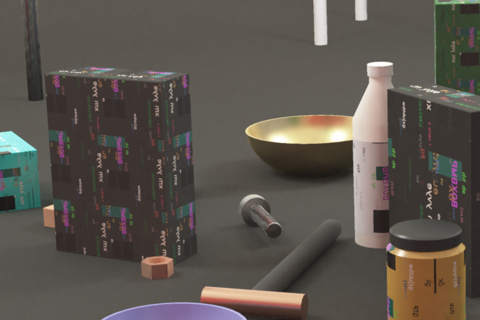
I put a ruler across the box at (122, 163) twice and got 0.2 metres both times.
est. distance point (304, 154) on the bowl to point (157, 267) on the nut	0.5 metres
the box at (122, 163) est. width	0.2 metres
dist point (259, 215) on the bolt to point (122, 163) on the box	0.2 metres
